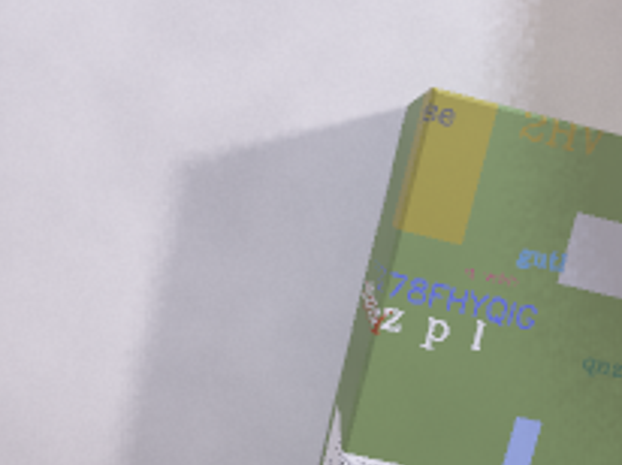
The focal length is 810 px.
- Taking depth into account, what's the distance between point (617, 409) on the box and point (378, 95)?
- ~0.078 metres.
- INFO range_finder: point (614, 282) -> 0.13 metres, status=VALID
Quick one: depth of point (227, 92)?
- ~0.169 metres.
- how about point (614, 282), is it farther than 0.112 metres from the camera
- Yes.
